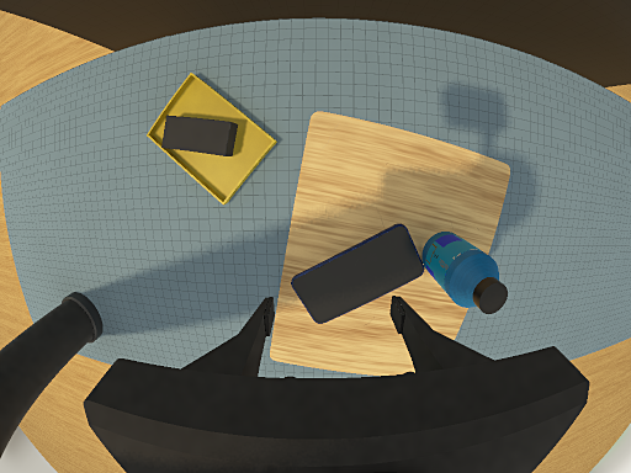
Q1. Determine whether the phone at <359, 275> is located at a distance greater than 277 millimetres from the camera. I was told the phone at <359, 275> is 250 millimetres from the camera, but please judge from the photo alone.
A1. yes

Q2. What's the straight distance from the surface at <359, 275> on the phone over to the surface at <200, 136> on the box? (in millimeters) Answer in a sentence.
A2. Taking depth into account, the surface at <359, 275> on the phone and the surface at <200, 136> on the box are 231 millimetres apart.

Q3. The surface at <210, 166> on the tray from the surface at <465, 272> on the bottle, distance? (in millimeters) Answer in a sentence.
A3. The 3D distance between the surface at <210, 166> on the tray and the surface at <465, 272> on the bottle comes to 284 millimetres.

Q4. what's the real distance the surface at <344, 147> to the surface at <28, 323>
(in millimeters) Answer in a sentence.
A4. The straight-line distance between the surface at <344, 147> and the surface at <28, 323> is 2426 millimetres.

